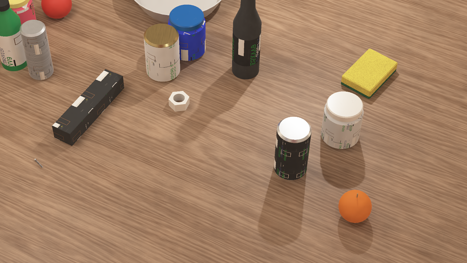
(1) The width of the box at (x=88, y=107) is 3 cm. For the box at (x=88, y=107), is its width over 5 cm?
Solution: No.
